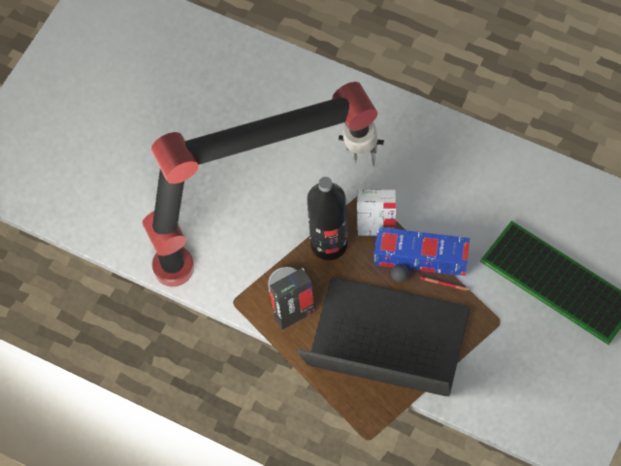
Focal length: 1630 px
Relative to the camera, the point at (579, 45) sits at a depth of 16.1 ft.
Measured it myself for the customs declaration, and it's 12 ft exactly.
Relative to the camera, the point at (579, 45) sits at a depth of 12 ft.
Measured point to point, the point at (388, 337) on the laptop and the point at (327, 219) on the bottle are 0.8 ft apart.
